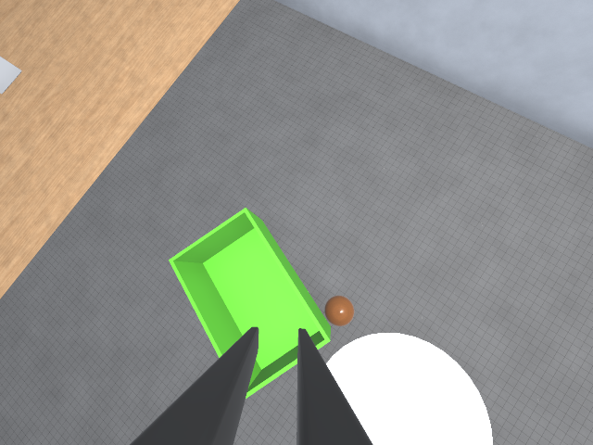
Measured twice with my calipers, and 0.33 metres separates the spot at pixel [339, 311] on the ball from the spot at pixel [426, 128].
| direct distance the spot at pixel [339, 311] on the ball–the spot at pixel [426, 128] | 0.33 metres |
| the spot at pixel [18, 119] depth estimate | 1.488 metres |
